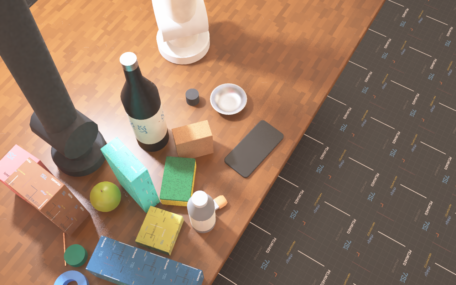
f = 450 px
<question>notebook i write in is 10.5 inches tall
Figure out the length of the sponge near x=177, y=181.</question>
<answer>4.2 inches</answer>
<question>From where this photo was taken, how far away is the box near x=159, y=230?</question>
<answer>36.5 inches</answer>
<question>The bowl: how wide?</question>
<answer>3.5 inches</answer>
